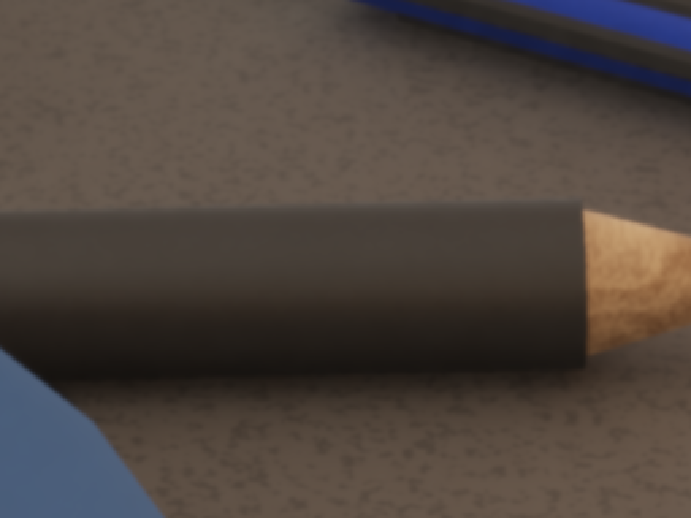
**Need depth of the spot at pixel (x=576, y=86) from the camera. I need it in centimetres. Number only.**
56.6

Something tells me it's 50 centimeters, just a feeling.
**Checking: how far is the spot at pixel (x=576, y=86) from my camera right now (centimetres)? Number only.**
56.6

